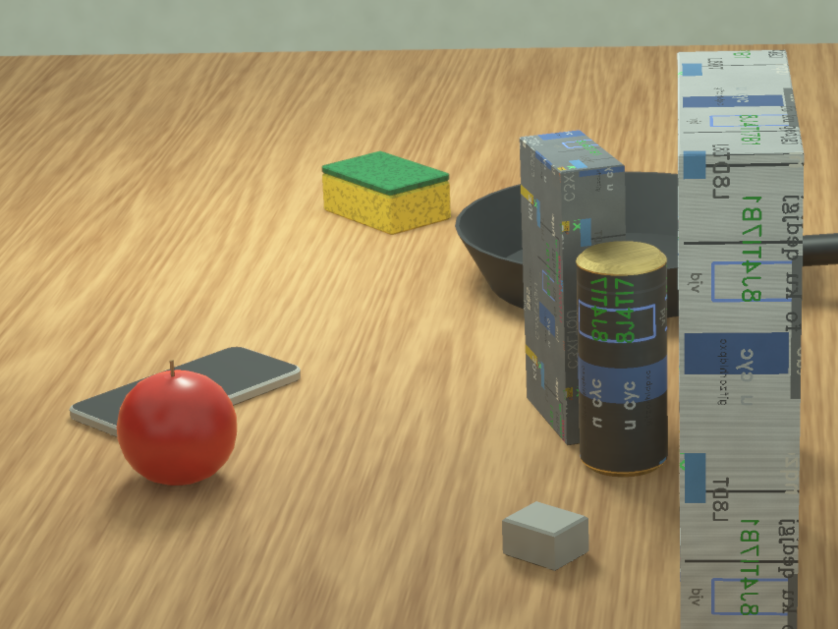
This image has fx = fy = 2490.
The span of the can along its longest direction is 0.5 ft.
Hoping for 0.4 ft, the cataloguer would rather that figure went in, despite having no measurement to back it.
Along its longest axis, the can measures 0.5 ft.
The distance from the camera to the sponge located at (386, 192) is 6.4 ft.
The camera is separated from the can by 4.8 ft.
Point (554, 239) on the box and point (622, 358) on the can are 0.3 ft apart.
